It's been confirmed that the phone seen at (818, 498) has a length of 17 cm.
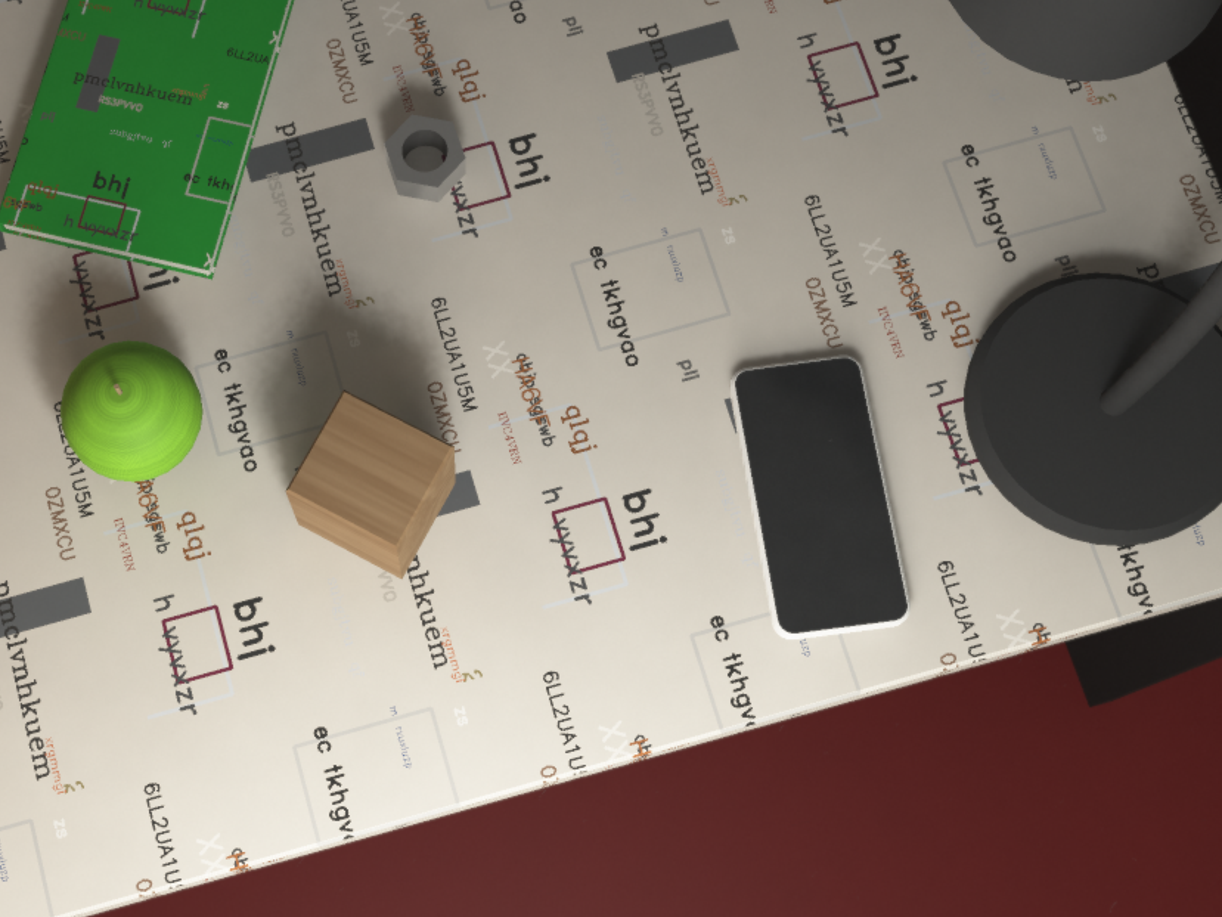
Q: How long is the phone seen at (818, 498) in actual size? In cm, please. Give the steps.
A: True size ≈ 17.0 cm (your figure)
So the length is 17.0 cm.
